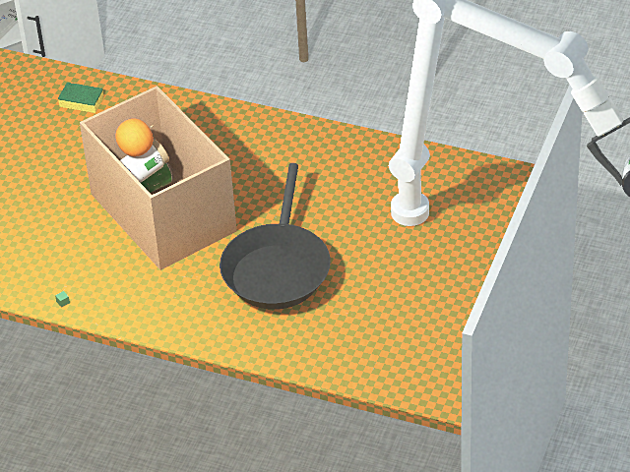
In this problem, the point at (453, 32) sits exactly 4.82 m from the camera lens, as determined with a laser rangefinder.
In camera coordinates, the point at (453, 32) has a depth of 4.82 m.
